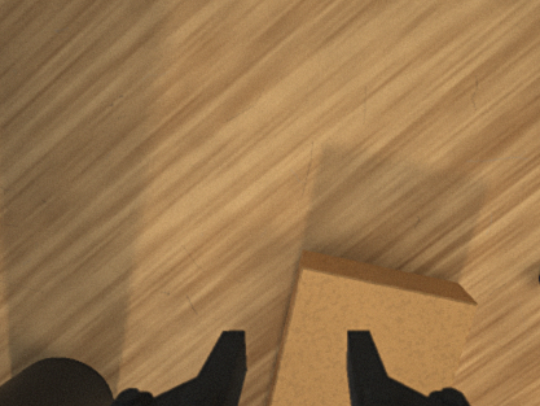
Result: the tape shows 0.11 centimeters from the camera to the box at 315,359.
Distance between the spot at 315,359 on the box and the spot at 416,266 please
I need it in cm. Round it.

My estimate is 6 centimeters.

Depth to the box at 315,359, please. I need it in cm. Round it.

Roughly 18 centimeters. The 0.11 centimeters figure must have the wrong number or unit.

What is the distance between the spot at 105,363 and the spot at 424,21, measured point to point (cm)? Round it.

Looks like 22 centimeters.

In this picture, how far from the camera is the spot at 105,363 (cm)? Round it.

It's about 22 centimeters away.

